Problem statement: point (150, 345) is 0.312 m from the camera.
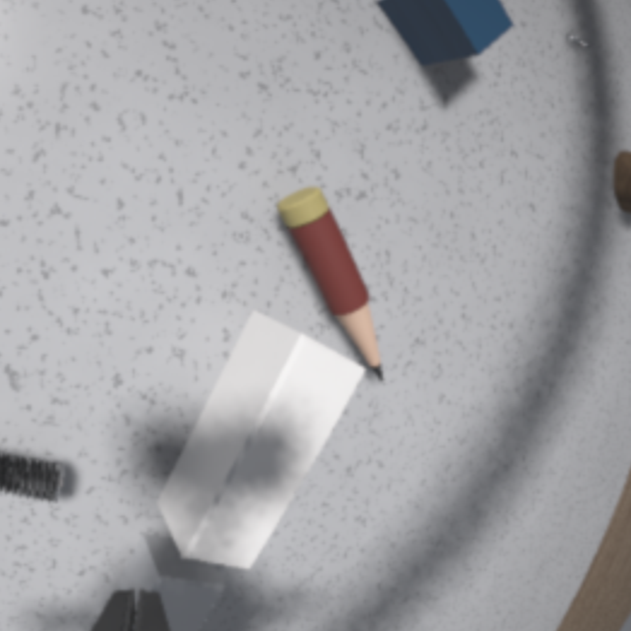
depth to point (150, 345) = 0.312 m
